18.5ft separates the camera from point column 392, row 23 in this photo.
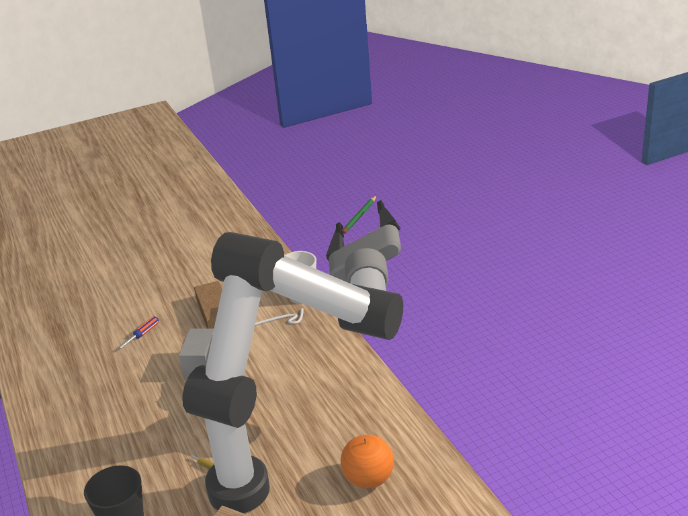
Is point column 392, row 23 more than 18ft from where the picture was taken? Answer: Yes
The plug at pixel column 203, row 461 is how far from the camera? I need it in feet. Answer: 4.9ft
